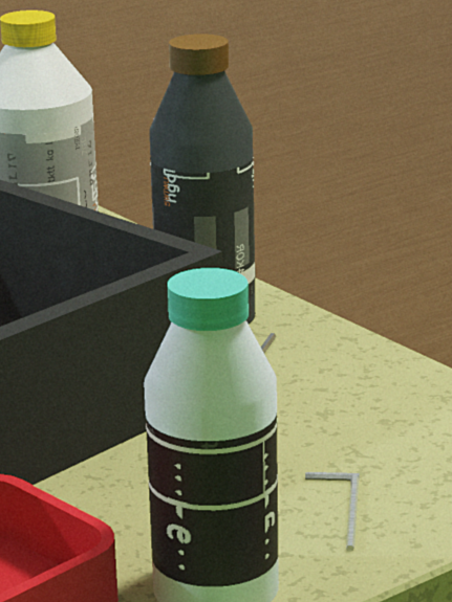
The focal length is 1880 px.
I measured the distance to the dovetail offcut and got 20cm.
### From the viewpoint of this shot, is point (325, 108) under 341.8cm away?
no

